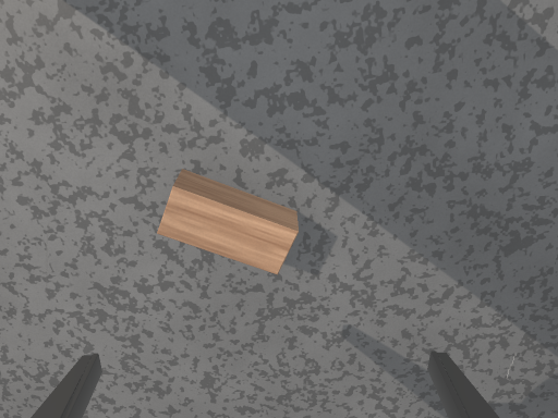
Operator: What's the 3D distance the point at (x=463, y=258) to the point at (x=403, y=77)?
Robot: 9 cm
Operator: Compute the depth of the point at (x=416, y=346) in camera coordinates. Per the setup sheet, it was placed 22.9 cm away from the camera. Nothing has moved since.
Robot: 22.9 cm
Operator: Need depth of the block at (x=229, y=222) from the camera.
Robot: 17.5 cm
